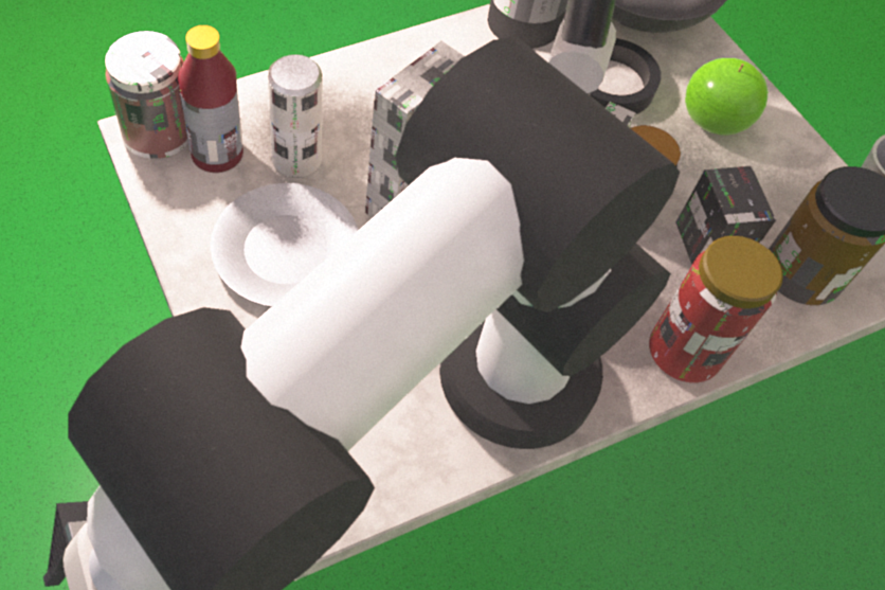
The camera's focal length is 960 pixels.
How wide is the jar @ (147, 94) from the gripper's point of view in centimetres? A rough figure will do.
roughly 7 centimeters
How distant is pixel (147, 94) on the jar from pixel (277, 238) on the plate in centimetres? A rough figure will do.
roughly 19 centimeters
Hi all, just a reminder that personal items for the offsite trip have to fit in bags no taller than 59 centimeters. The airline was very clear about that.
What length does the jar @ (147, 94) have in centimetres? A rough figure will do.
roughly 13 centimeters
